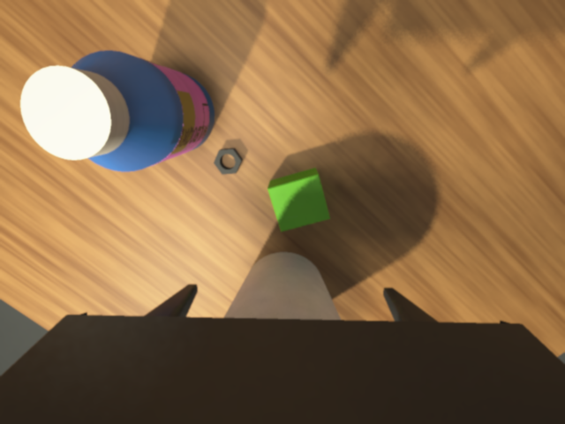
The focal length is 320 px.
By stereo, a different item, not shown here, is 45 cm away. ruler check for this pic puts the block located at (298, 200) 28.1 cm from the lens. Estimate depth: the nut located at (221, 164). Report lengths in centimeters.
It's 30.1 cm away.
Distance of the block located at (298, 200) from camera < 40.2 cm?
yes
